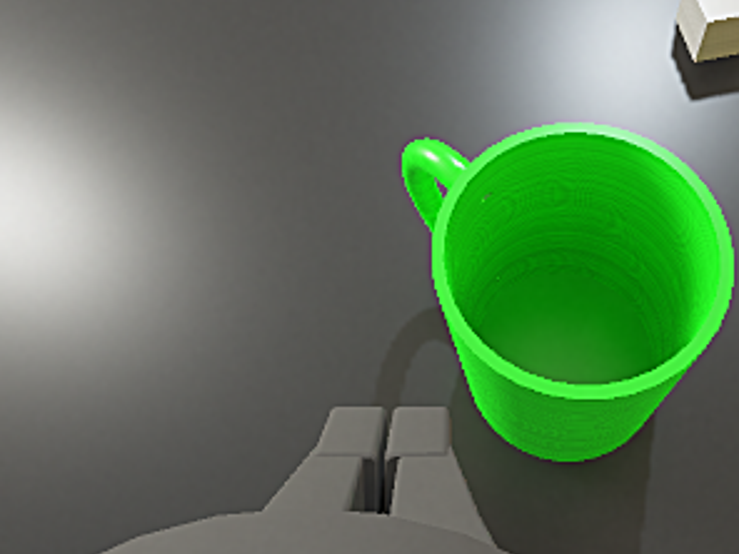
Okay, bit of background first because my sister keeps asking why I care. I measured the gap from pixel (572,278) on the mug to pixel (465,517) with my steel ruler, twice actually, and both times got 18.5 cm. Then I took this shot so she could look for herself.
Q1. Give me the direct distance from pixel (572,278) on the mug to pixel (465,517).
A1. 18.5 cm

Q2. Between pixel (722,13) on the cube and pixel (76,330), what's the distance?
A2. about 30.2 cm

